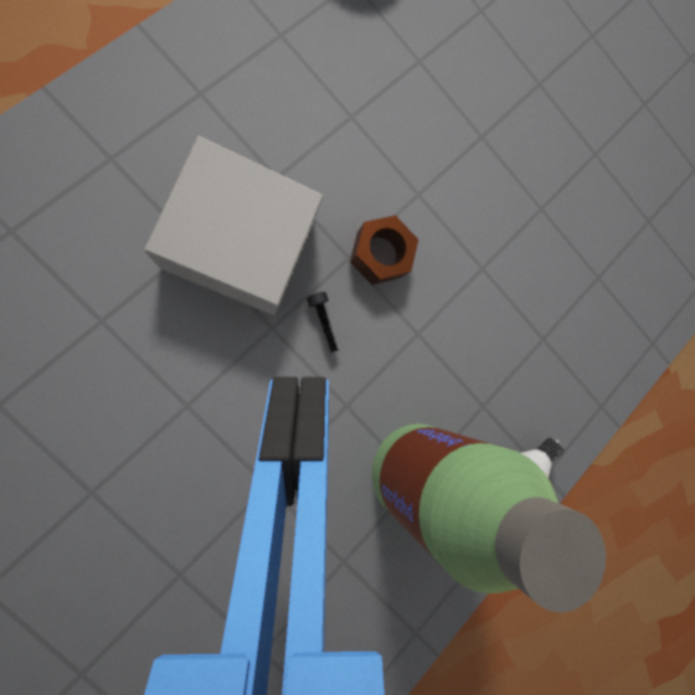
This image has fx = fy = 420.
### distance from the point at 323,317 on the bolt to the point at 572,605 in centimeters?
~15.9 centimeters.

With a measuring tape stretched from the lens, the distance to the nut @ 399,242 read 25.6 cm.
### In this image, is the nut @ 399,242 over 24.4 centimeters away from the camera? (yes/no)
Yes.

